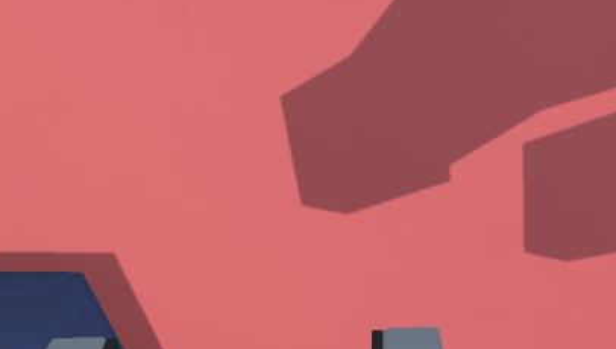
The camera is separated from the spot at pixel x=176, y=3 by 148 mm.
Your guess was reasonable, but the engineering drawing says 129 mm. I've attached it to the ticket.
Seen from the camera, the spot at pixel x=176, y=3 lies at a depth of 129 mm.
